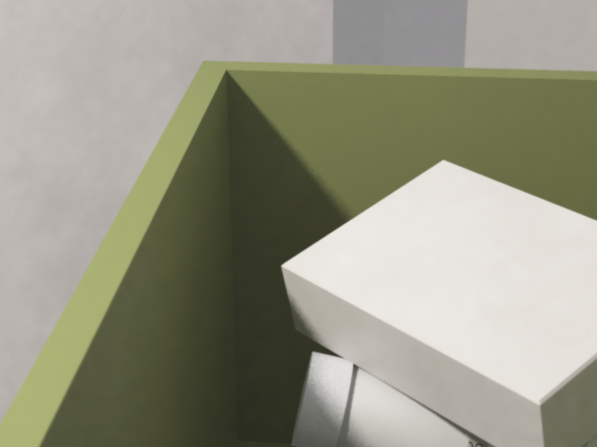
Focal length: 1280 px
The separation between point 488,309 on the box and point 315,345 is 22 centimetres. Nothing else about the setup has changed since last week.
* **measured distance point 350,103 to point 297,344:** 13.9 centimetres.
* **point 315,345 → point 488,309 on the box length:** 22 centimetres.
